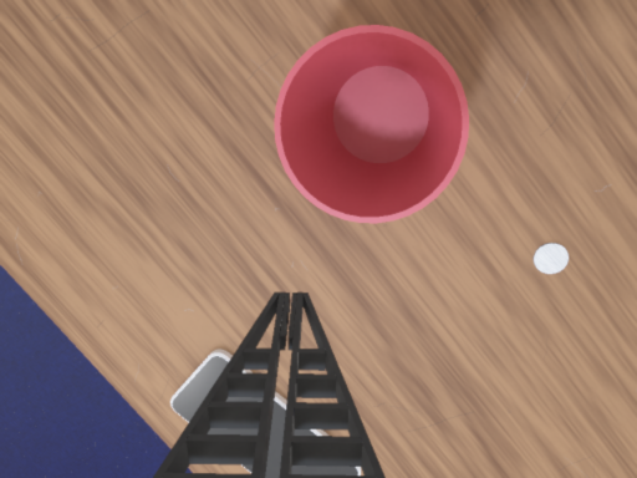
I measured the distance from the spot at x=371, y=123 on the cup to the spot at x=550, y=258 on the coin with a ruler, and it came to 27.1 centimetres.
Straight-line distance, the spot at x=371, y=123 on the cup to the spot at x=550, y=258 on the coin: 27.1 centimetres.
